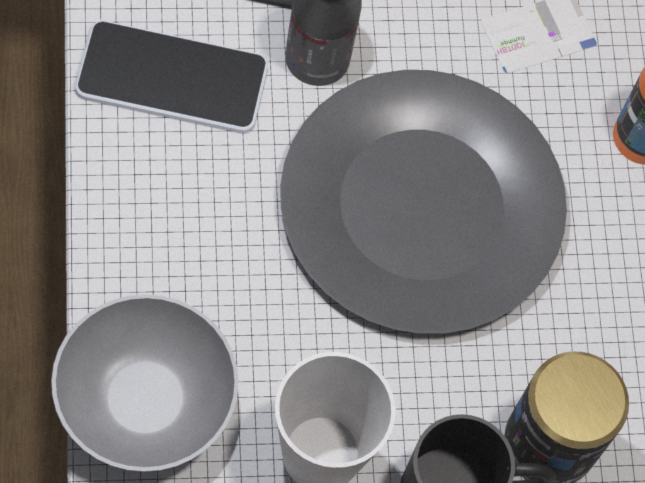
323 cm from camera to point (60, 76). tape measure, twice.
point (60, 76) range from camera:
323 cm
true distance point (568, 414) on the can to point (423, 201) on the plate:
34 cm
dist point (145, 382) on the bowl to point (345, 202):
29 cm
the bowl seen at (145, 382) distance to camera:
204 cm
